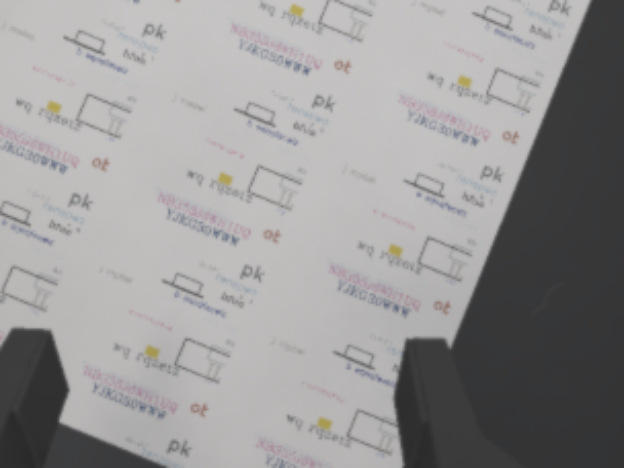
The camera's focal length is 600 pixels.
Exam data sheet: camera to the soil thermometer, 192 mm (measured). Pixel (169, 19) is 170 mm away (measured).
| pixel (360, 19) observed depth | 174 mm |
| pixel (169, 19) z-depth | 170 mm |
